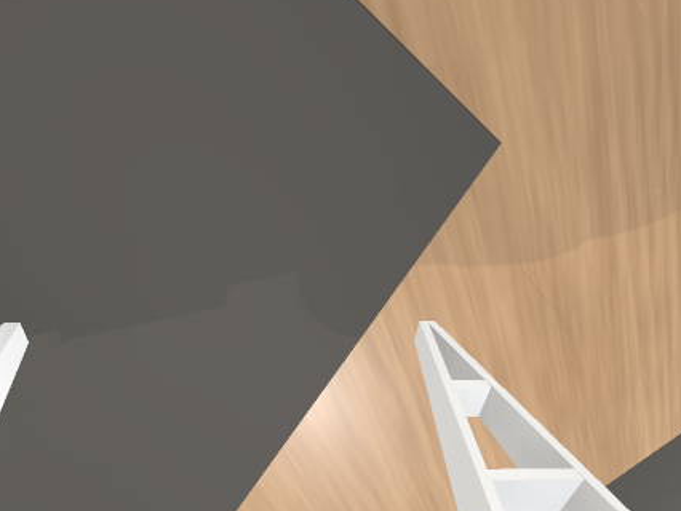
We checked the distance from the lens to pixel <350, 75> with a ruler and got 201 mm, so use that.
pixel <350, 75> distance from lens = 201 mm
